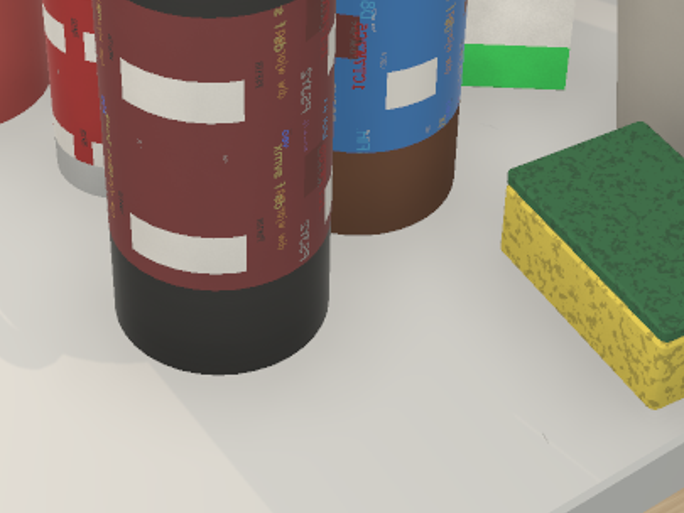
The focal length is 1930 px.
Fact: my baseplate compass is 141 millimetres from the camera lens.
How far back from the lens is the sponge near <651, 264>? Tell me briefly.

It's 651 millimetres away.

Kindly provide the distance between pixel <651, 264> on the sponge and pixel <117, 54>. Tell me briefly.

~195 millimetres

